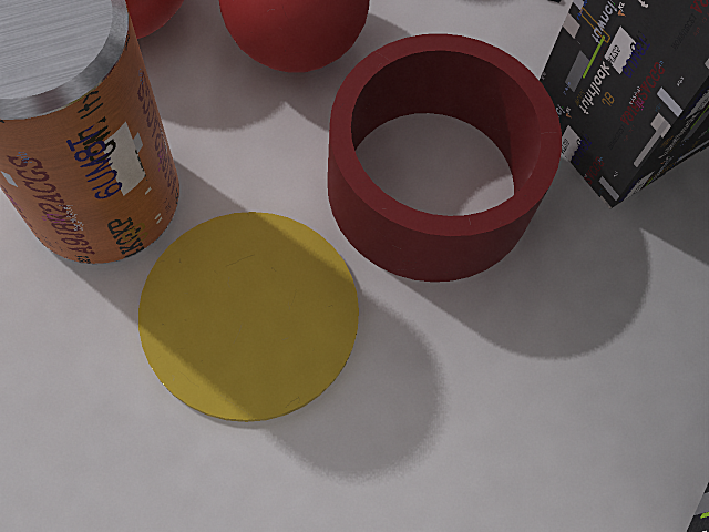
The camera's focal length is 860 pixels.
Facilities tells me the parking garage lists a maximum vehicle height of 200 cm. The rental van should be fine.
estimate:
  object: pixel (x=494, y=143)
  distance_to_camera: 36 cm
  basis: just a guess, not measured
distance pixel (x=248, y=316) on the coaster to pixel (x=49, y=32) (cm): 13.9
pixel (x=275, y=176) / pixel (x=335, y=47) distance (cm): 6.2
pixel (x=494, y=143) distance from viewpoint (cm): 39.4
